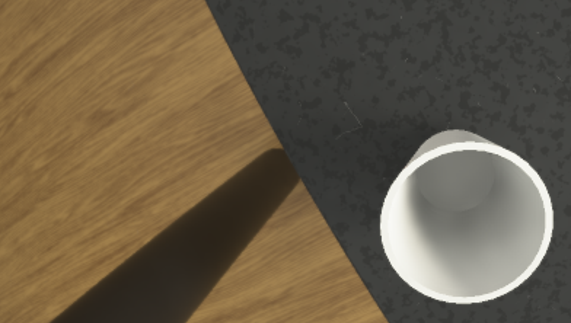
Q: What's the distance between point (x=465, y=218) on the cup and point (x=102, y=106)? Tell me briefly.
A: A straight line from point (x=465, y=218) on the cup to point (x=102, y=106) would be 95.8 centimetres long.
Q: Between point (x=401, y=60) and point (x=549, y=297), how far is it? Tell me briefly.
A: The straight-line distance between point (x=549, y=297) and point (x=401, y=60) is 16.5 centimetres.
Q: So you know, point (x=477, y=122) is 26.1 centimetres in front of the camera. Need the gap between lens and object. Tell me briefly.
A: Along the camera's viewing axis, point (x=477, y=122) is 26.1 centimetres out.
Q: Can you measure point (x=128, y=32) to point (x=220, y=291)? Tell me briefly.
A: From point (x=128, y=32) to point (x=220, y=291) it is 56.8 centimetres.
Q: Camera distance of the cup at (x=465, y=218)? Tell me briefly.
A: The z-distance from the camera to the cup at (x=465, y=218) is 26.1 centimetres.
